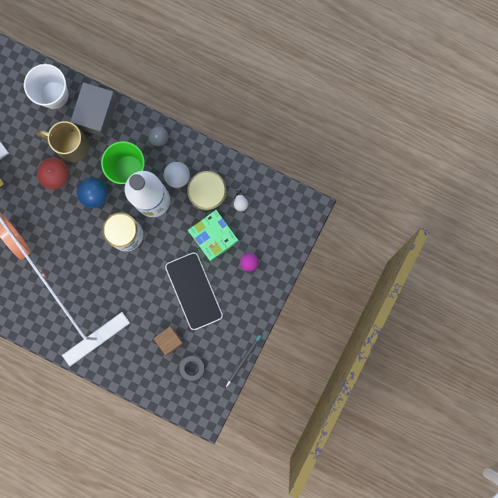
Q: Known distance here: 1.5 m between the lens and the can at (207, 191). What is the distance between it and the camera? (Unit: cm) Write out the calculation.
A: Depth = 150.0 cm (given)
Answer: 150.0 cm
